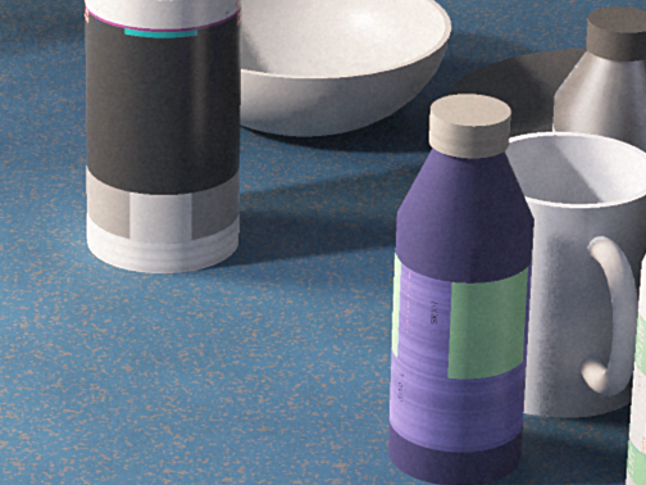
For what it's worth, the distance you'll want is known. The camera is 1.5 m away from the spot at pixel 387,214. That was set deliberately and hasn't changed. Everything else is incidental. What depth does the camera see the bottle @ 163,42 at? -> 1.386 m from the camera.
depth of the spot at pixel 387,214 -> 1.5 m from the camera.
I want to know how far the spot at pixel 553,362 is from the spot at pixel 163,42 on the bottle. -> Straight line: 0.234 m.
